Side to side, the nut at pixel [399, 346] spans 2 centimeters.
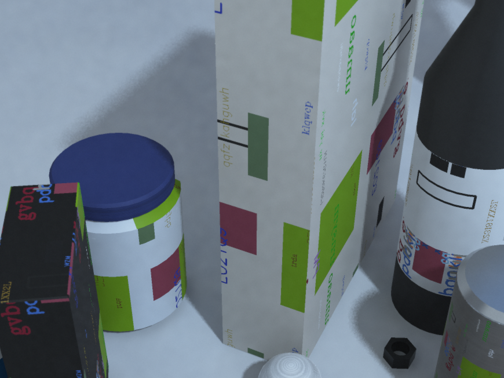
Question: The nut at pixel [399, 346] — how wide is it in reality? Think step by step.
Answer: Physical size ≈ 2.0 cm (as stated)
Answer: 2.0 cm
